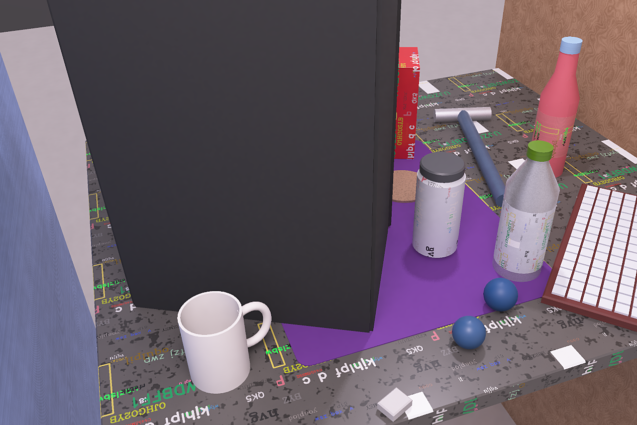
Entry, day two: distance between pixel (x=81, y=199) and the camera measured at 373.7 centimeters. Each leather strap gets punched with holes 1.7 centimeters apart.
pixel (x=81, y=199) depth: 373.7 centimeters
